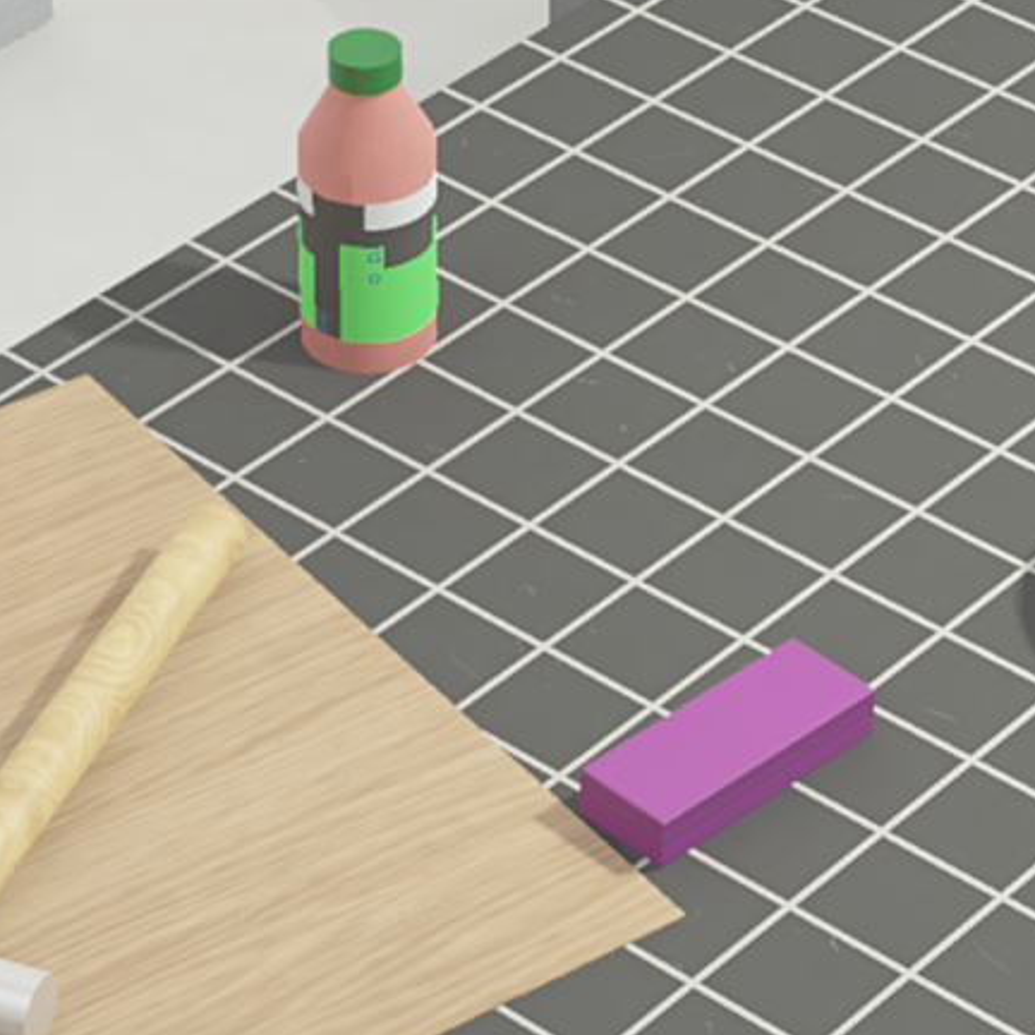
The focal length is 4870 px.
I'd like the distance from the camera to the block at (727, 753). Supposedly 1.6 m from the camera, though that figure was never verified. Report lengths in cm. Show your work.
Physical size: about 4.7 cm
Edges: (694, 699), (761, 804)
Size in the image = sqrt((761 - 694)^2 + (804 - 699)^2) = 125 px
Distance = focal length * physical size / size in the image = 4870 * 4.7 / 125 = 183.1 cm
